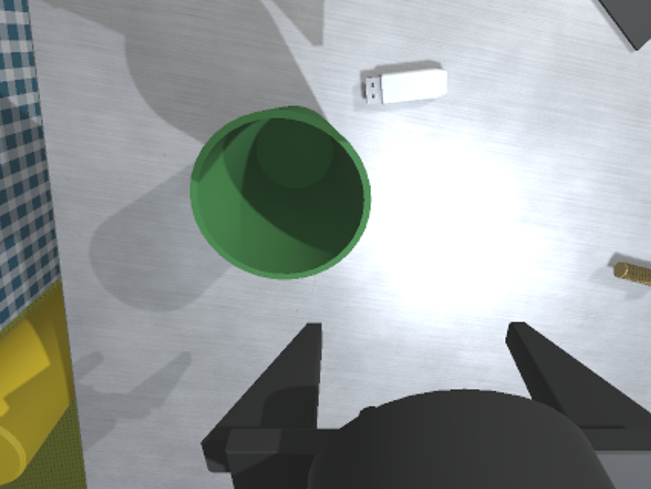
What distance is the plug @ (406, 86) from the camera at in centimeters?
22.9 centimeters
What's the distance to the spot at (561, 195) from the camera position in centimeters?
26.8 centimeters
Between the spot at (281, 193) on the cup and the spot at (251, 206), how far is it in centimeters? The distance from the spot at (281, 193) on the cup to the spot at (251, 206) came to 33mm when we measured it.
3.3 centimeters
